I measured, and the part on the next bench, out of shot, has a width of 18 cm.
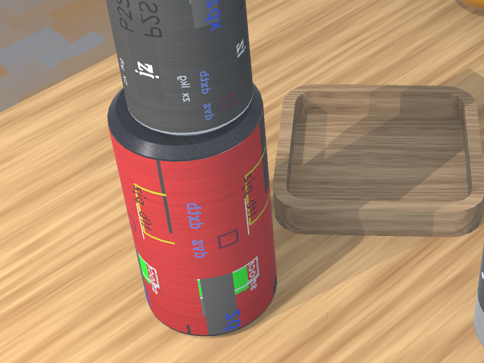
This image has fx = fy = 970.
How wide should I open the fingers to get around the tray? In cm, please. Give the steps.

Distance from the camera ≈ 53.9 cm
Opposite edges: (275, 158), (481, 162)
Span in pixels = √((481 - 275)² + (162 - 158)²) = 206 px
Real span = distance from the camera × span in pixels / focal length = 53.9 × 206 / 970 = 11.4 cm
